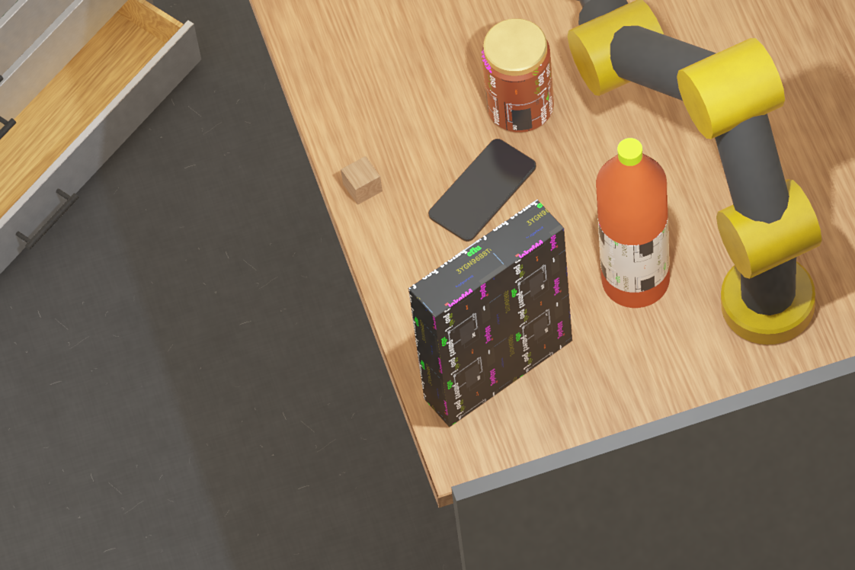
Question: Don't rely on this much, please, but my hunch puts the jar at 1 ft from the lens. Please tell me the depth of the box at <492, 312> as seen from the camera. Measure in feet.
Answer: 15.7 ft

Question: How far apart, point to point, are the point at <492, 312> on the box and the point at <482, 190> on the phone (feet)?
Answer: 1.2 ft

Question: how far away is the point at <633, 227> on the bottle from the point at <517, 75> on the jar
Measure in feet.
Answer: 1 ft

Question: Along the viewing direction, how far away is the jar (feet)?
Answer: 16.5 ft

